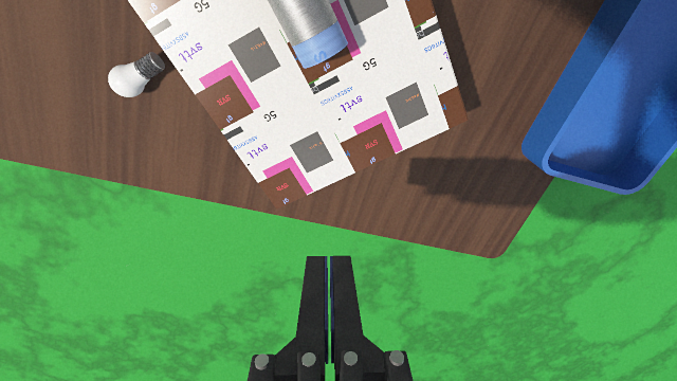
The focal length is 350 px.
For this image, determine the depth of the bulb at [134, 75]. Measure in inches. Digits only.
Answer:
8.1
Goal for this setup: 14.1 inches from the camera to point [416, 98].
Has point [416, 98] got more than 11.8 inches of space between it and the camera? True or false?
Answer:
False
